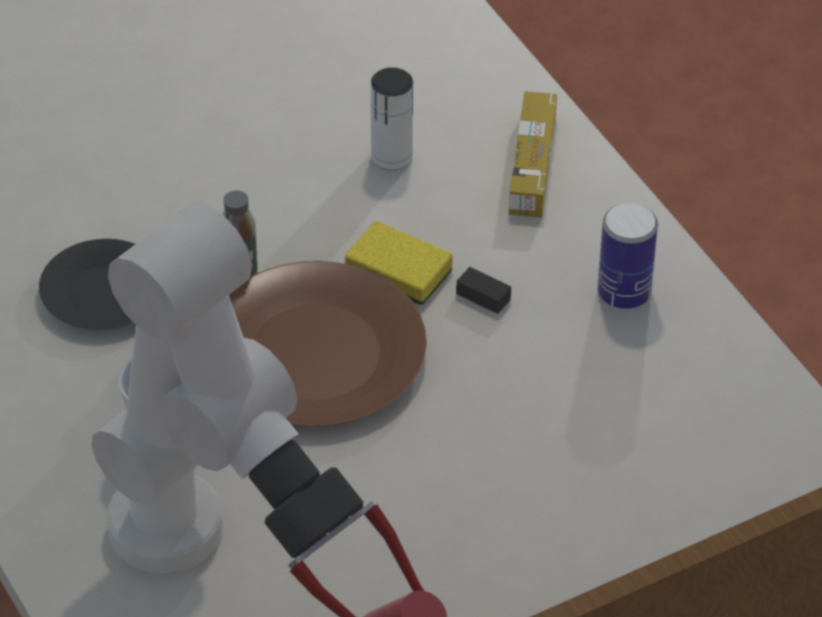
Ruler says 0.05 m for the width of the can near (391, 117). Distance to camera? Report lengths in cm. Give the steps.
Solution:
Actual size: about 5.0 cm (your figure)
Edge pixels: (371, 118), (412, 118)
Apparent size = 412 - 371 = 41 px
Focal length: about 2870 px
Depth = focal length * actual size / apparent size = 2870 * 5.0 / 41 = 350.0 cm
